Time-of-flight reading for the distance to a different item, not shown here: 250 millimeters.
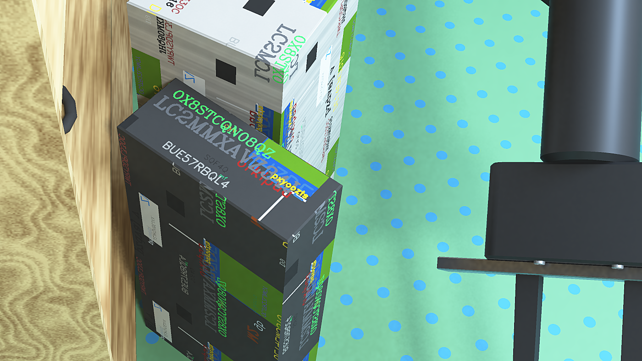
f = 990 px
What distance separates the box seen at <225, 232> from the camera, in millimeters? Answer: Relative to the camera, the box seen at <225, 232> sits at a depth of 424 millimeters.
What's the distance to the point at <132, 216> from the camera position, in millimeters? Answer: The scene depth at the point at <132, 216> is 477 millimeters.
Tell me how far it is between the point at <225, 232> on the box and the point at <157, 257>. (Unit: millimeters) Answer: As the crow flies, the point at <225, 232> on the box to the point at <157, 257> is 79 millimeters.
